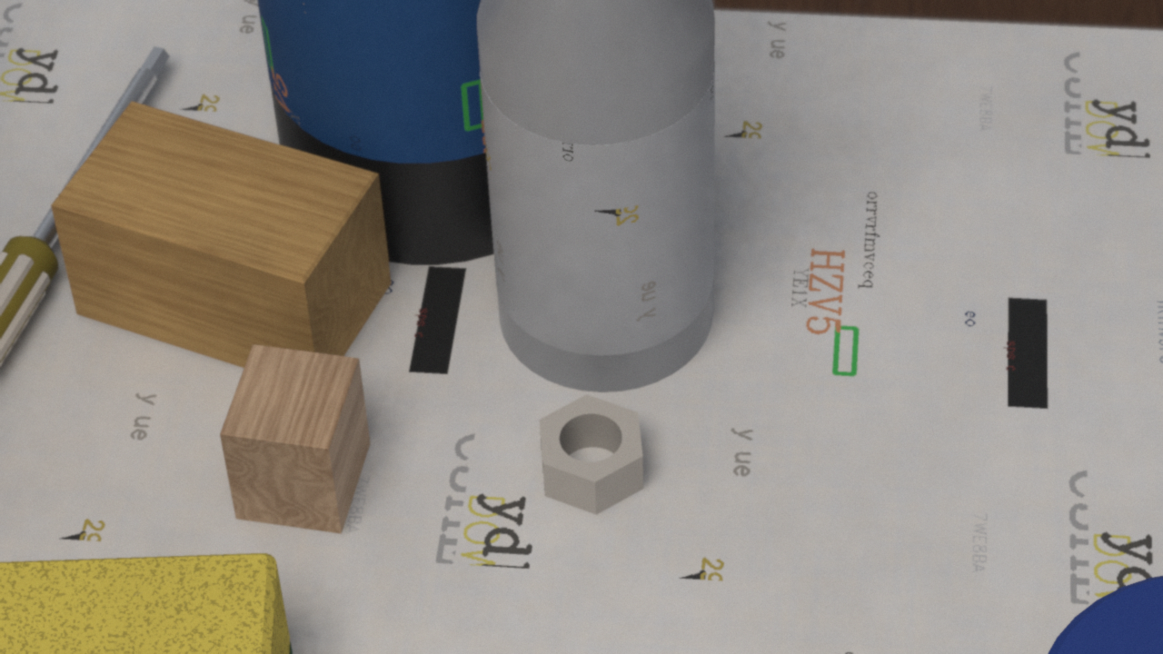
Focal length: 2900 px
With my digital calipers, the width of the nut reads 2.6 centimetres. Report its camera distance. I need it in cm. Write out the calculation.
True span ~ 2.6 cm (from the question)
Edges: (541, 458), (641, 450)
Apparent span = sqrt((641 - 541)**2 + (458 - 450)**2) = 100 px
Distance from the camera = focal length * true span / apparent span = 2900 * 2.6 / 100 = 75.4 cm
